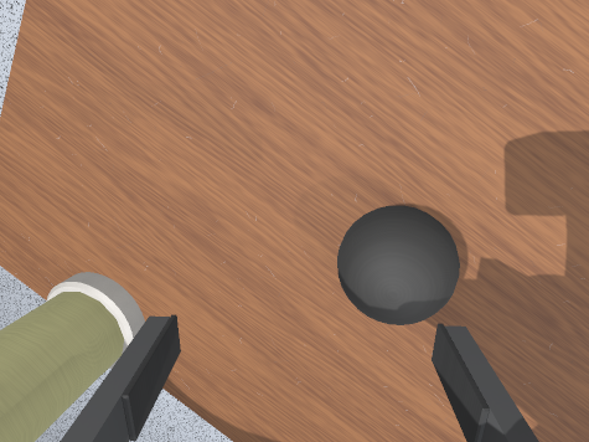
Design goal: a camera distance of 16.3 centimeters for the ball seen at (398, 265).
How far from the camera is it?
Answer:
18 centimeters
